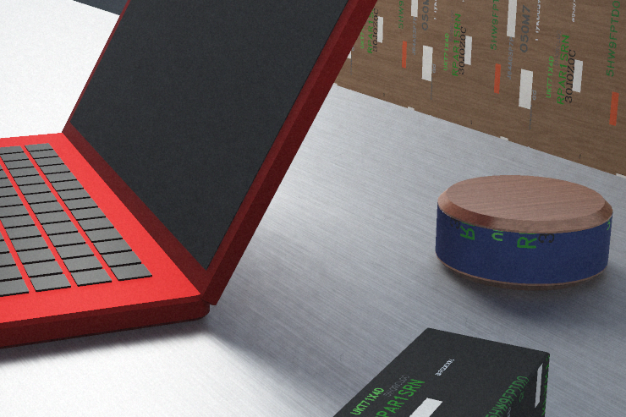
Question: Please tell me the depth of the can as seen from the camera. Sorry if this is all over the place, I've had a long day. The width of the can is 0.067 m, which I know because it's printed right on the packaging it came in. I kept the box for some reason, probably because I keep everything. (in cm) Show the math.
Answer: Physical size ≈ 6.7 cm (as stated)
Edges: (436, 227), (609, 238)
Size in pixels = √((609 - 436)² + (238 - 227)²) = 173 px
Focal length ≈ 1160 px
Depth = focal length × physical size / size in pixels = 1160 × 6.7 / 173 = 44.9 cm
